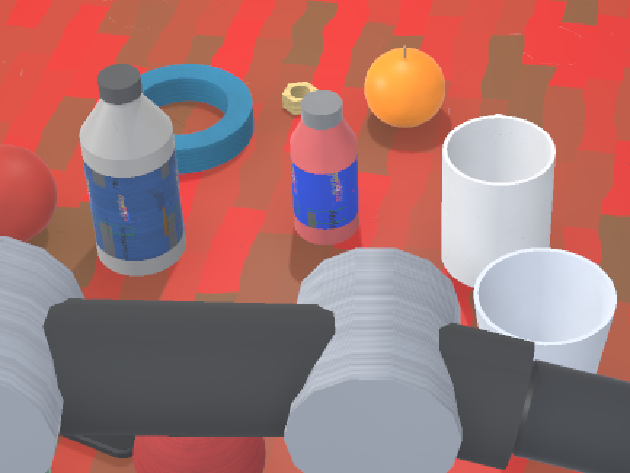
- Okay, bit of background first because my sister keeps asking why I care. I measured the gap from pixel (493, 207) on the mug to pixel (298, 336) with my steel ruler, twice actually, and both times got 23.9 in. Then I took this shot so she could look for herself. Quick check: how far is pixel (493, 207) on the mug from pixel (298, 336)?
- 23.9 in
